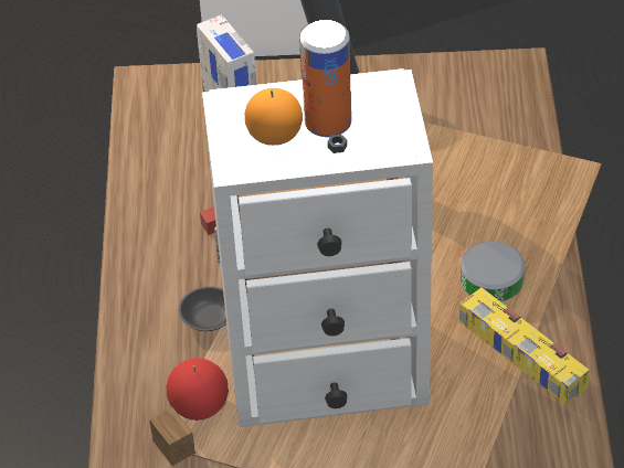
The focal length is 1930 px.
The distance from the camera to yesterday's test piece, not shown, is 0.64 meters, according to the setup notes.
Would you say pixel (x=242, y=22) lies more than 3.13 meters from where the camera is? yep
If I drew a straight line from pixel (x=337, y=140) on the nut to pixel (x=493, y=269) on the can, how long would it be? A straight line from pixel (x=337, y=140) on the nut to pixel (x=493, y=269) on the can would be 0.48 meters long.
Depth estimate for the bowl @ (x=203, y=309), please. Relative to the camera, the bowl @ (x=203, y=309) sits at a depth of 2.56 meters.
